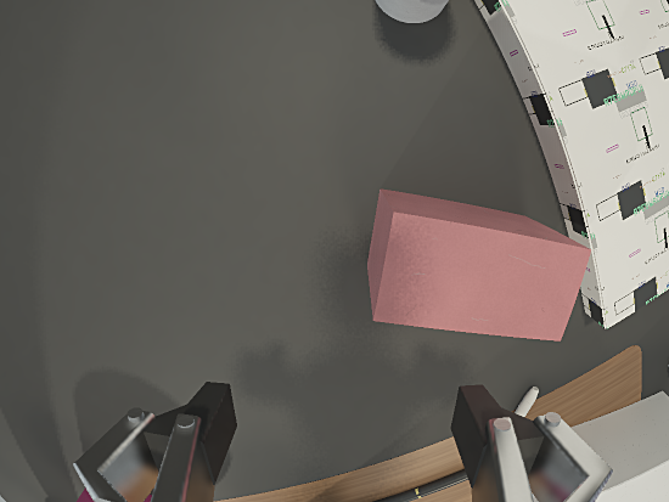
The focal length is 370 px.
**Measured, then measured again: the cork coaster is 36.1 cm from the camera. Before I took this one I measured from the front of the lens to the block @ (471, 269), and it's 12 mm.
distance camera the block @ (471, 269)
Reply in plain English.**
That 12 mm doesn't fit this picture. I'd estimate 12 cm.

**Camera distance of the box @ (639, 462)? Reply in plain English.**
Maybe 15.7 cm.

